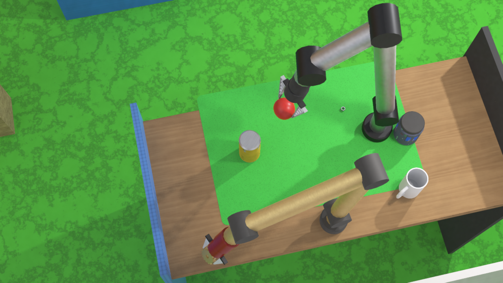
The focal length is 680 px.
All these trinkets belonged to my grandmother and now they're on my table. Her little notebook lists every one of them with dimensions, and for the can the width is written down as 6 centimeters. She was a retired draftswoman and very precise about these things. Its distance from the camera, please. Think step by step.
Physical size: about 6.0 cm (as stated)
Edges: (239, 146), (260, 146)
Apparent size = 260 - 239 = 21 px
Depth = focal length * physical size / apparent size = 680 * 6.0 / 21 = 194.3 cm
